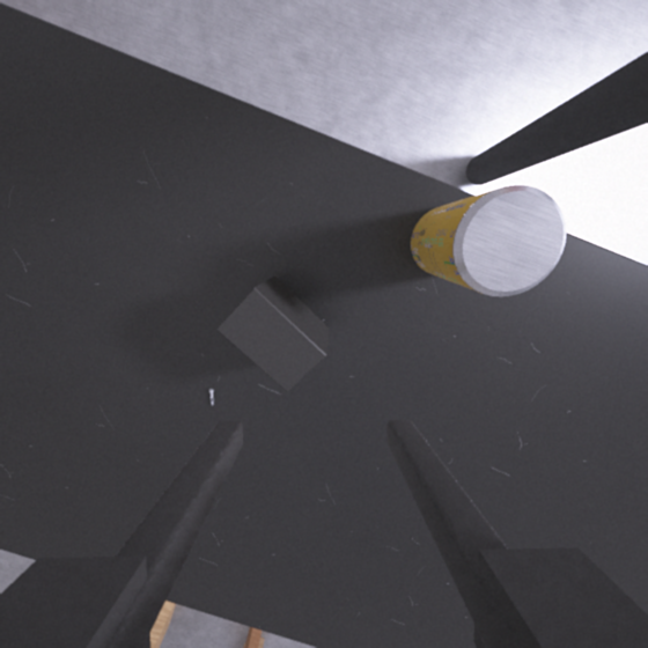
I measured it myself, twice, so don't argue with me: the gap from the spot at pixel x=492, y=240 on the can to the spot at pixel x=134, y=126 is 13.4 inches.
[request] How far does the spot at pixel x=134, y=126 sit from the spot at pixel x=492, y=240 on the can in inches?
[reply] 13.4 inches
